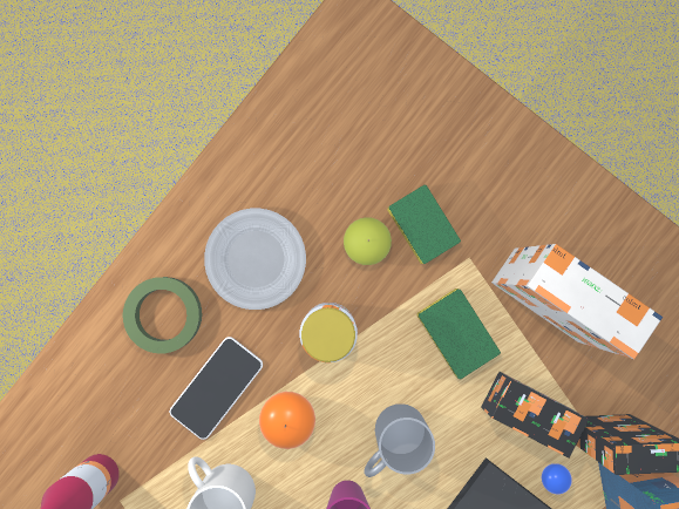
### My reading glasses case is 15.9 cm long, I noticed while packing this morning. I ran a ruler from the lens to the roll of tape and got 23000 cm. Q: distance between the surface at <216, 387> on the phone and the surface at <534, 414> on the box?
45.9 cm

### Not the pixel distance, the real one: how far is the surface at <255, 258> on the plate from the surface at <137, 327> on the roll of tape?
19.8 cm

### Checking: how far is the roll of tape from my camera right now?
Roughly 106.7 cm. The 23000 cm figure must have the wrong number or unit.

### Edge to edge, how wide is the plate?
14.9 cm

